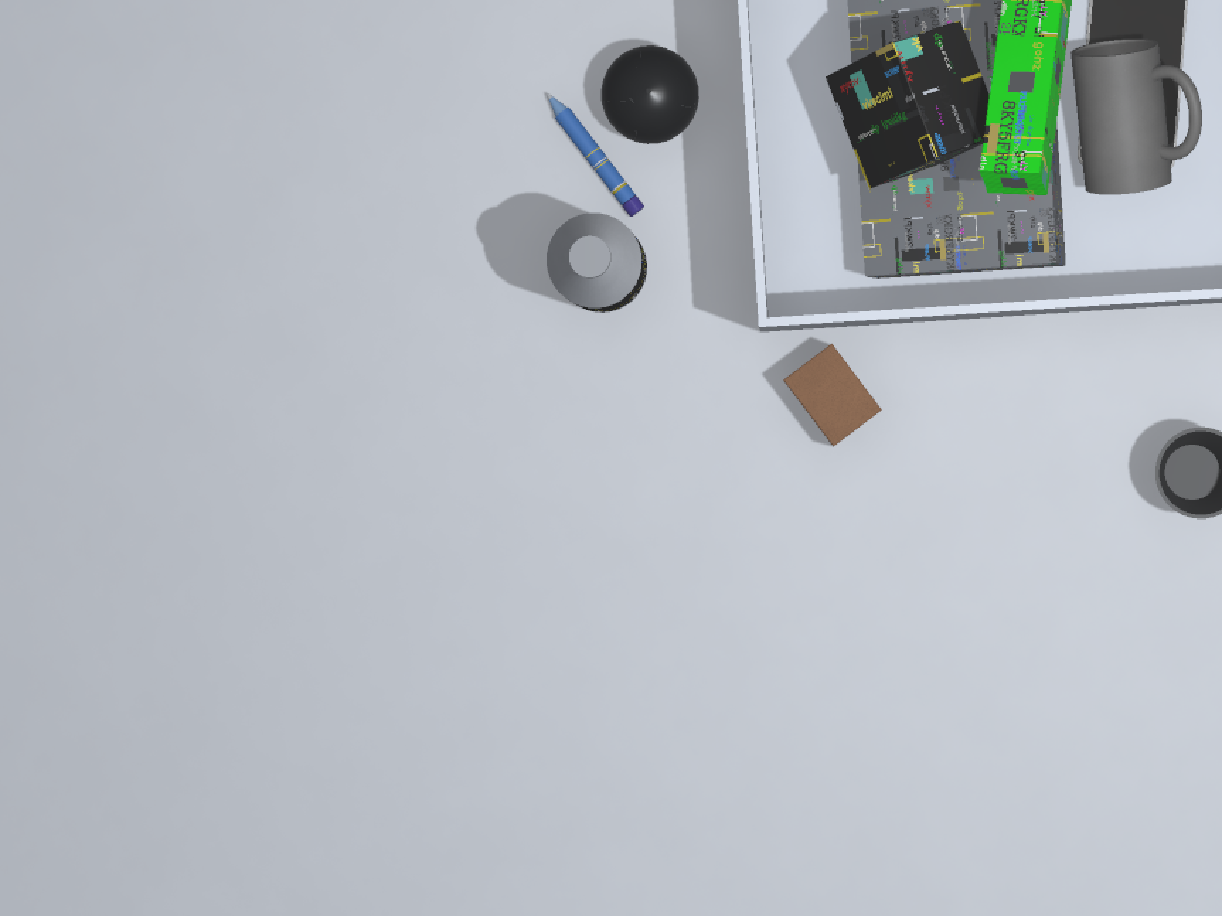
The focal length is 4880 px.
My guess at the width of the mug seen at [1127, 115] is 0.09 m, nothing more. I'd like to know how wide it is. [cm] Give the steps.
Distance from the camera ~ 365.4 cm
Opposite edges: (1078, 121), (1202, 108)
Size in the image = sqrt((1202 - 1078)**2 + (121 - 108)**2) = 125 px
Real size = distance from the camera * size in the image / focal length = 365.4 * 125 / 4880 = 9.4 cm
